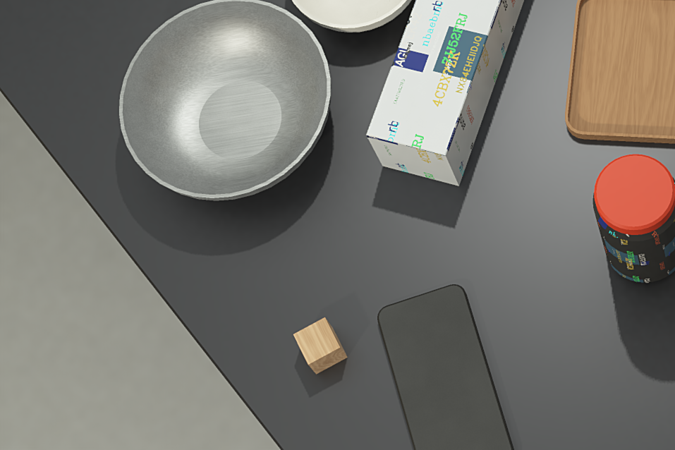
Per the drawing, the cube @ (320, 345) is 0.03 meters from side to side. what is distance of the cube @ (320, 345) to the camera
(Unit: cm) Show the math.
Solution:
True size = 3.0 cm (as stated)
Edges: (303, 354), (336, 337)
Size in pixels = sqrt((336 - 303)^2 + (354 - 337)^2) = 37 px
Focal length: about 1960 px
Depth = focal length * true size / size in pixels = 1960 * 3.0 / 37 = 158.9 cm
